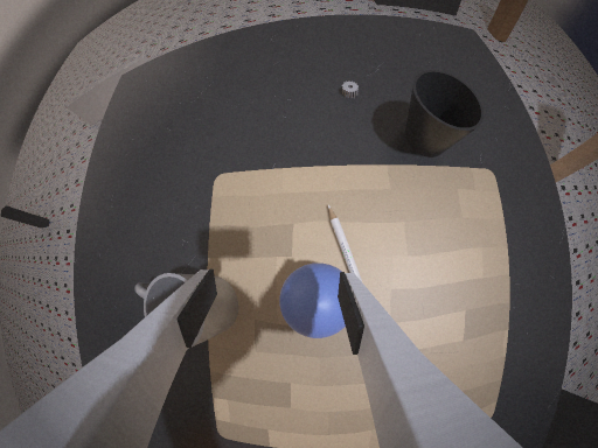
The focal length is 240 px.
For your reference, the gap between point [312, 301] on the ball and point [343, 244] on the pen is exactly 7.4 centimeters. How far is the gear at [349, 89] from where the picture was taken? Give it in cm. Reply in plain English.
The camera is 24.6 centimeters from the gear at [349, 89].
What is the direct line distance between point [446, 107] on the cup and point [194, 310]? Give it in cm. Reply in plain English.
I get 28.2 centimeters.
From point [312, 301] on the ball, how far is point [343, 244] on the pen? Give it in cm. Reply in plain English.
7.4 centimeters, as you mentioned.
